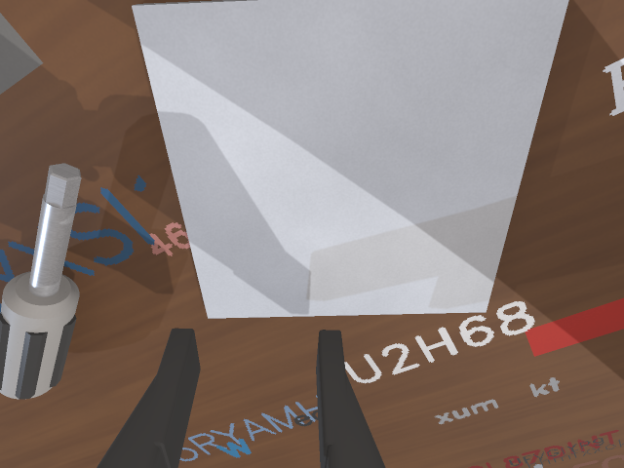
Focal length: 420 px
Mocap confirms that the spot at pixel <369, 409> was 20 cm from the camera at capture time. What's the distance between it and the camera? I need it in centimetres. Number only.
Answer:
20
